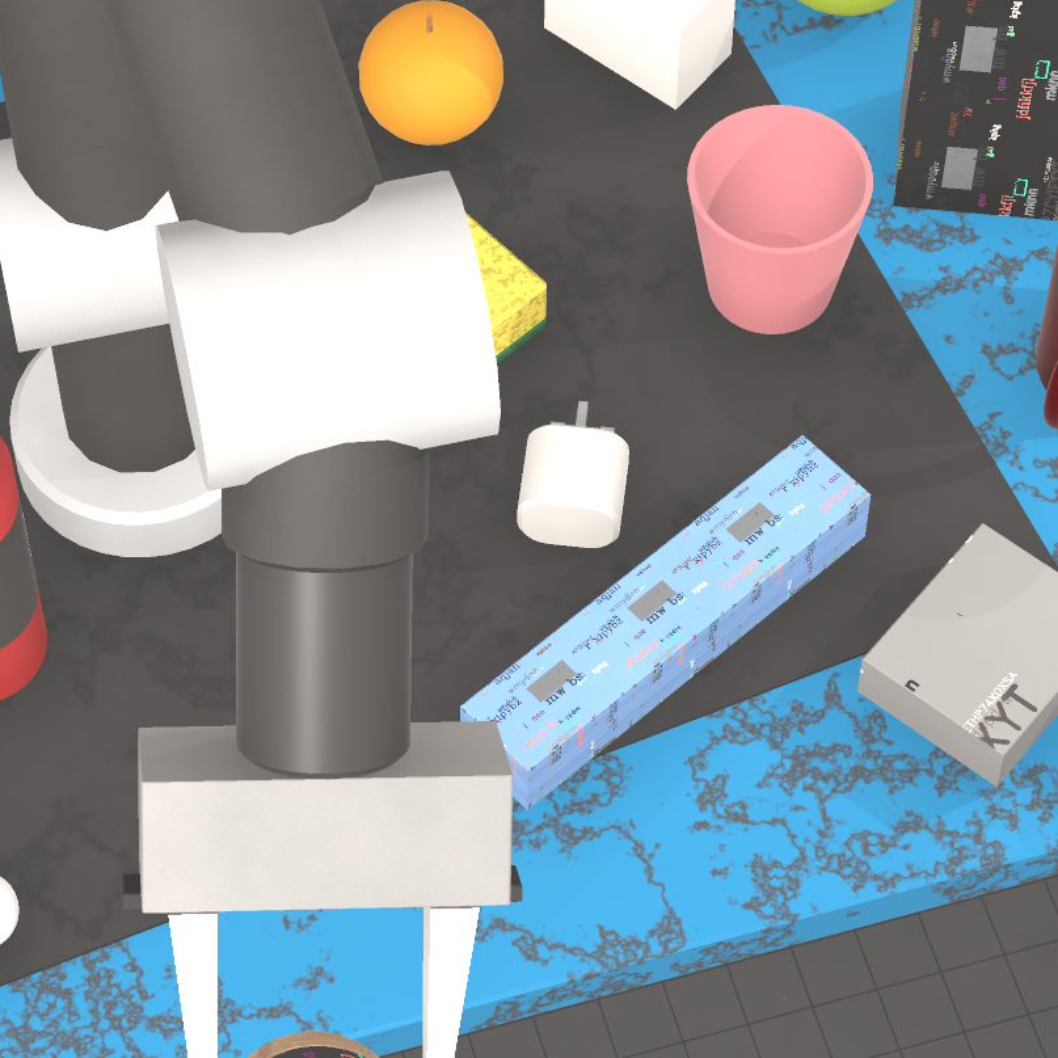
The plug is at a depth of 166 cm.
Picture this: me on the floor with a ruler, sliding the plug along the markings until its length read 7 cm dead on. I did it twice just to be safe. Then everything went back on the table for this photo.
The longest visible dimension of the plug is 7 cm.
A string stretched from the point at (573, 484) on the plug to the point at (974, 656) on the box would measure 20 cm.
